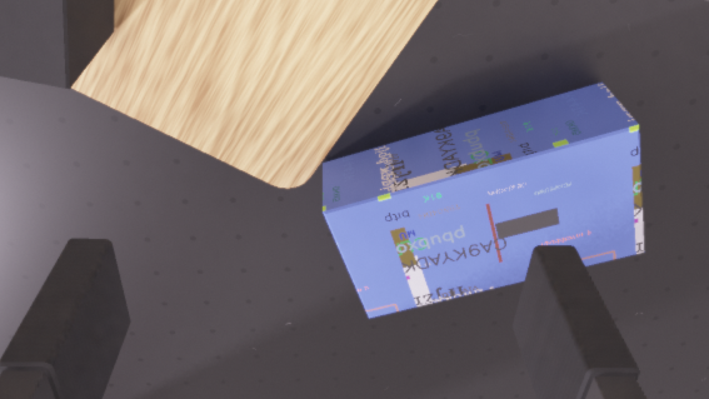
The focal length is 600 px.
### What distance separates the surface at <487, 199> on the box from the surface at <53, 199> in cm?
18 centimetres.

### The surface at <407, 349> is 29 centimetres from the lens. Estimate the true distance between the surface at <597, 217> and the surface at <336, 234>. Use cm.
9 centimetres.

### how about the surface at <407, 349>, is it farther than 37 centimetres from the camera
No.

